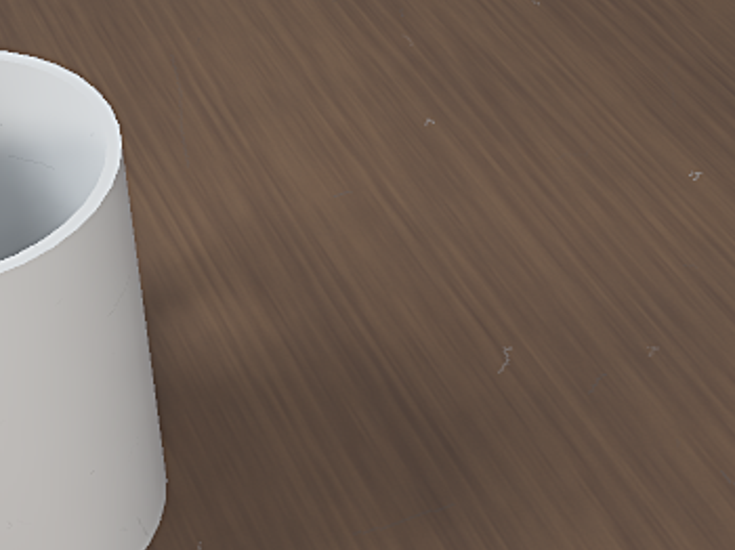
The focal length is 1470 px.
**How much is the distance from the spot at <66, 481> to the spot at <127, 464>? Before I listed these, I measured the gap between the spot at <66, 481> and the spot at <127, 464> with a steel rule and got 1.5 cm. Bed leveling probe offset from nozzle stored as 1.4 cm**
1.5 cm

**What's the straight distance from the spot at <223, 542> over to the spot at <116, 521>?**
2.4 cm

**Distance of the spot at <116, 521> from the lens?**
25.8 cm

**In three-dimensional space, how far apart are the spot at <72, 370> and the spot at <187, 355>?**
8.2 cm

